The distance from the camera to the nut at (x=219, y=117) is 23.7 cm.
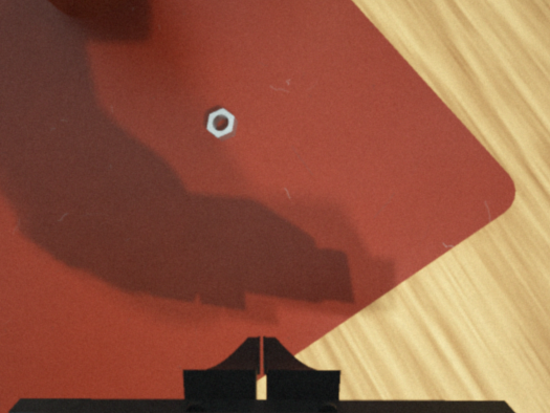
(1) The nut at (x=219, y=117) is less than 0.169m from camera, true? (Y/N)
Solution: N
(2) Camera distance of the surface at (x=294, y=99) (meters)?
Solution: 0.235m
